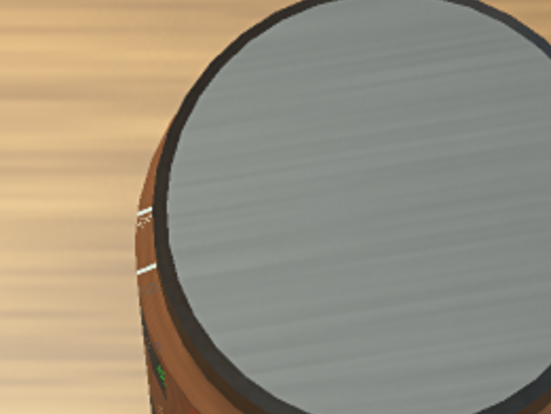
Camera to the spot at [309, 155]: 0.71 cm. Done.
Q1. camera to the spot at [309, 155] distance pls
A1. About 0.71 m, going by the photo. Is 0.71 cm a typo?

